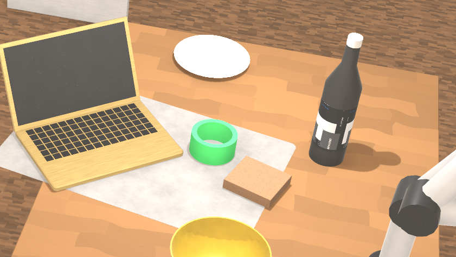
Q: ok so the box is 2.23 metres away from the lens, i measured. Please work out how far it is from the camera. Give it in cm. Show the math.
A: Distance = 223.0 cm (your figure)
There's nothing to calculate: the depth is 223.0 cm.
